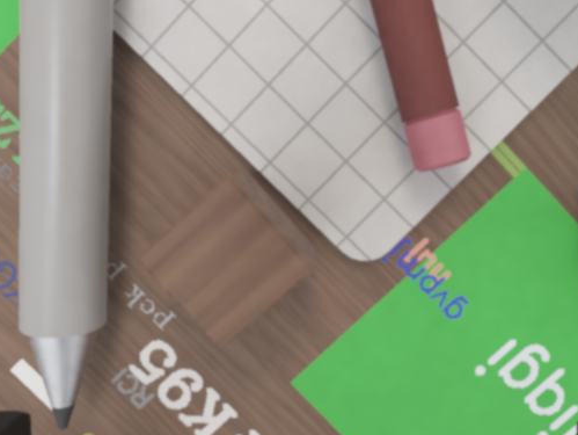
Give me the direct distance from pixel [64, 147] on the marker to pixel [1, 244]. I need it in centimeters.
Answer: 4.4
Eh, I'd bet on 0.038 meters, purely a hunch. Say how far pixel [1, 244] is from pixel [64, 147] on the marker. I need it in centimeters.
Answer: 4.4
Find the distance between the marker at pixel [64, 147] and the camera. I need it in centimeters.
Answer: 10.4
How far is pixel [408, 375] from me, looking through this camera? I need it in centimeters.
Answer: 12.9
